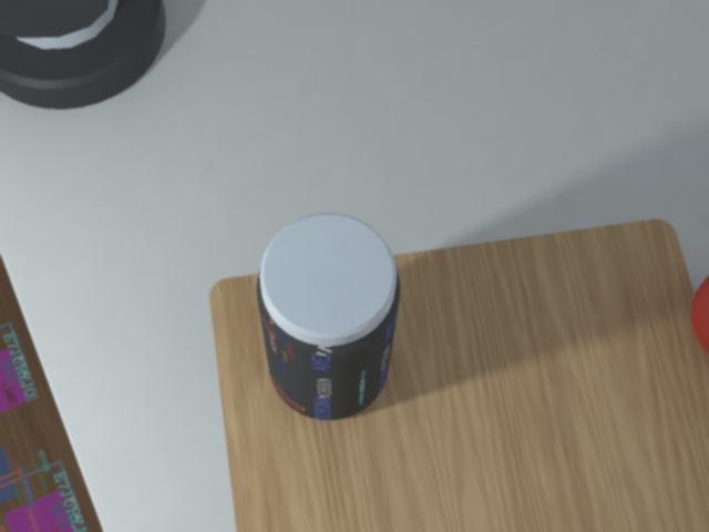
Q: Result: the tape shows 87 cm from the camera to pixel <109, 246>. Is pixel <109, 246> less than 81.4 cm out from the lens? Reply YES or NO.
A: NO
